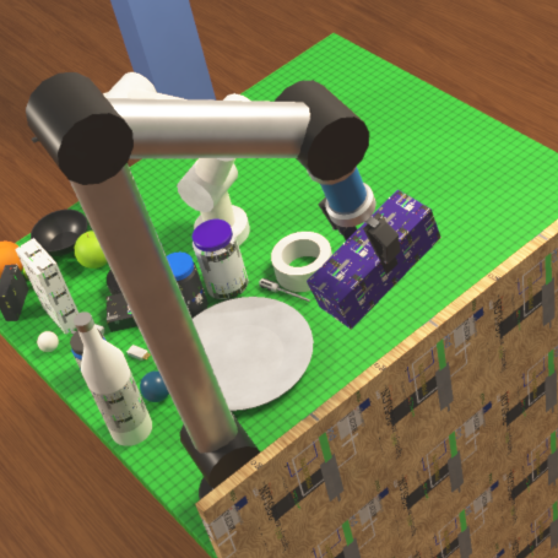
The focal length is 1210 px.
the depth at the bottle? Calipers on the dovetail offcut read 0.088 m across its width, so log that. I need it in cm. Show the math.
Physical size ≈ 7.2 cm
Edge pixels: (88, 387), (127, 369)
Size in pixels = √((127 − 88)² + (387 − 369)²) = 43 px
Depth = focal length × physical size ÷ size in pixels = 1210 × 7.2 ÷ 43 = 202.6 cm
